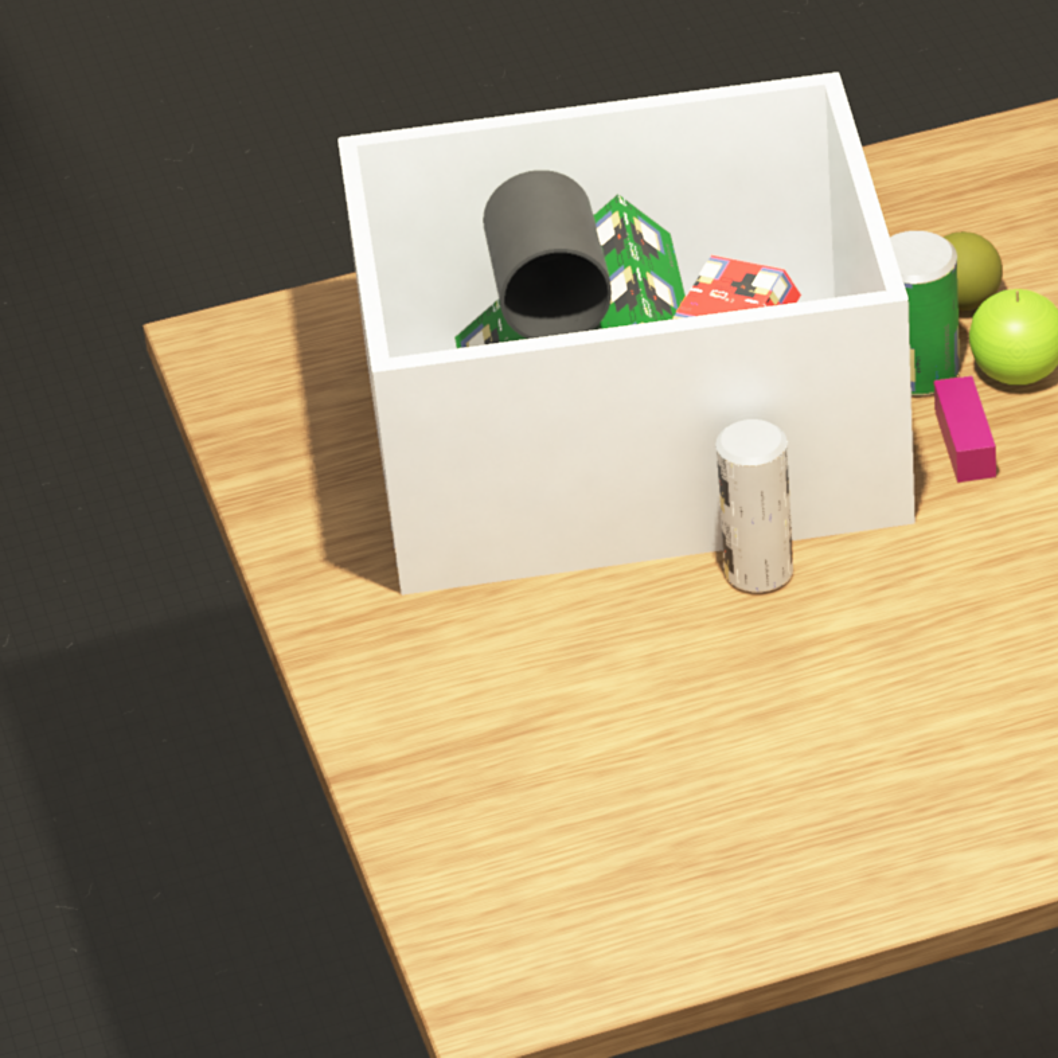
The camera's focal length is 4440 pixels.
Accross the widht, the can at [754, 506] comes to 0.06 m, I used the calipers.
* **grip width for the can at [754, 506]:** 0.06 m
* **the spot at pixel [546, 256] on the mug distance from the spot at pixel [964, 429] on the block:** 0.41 m
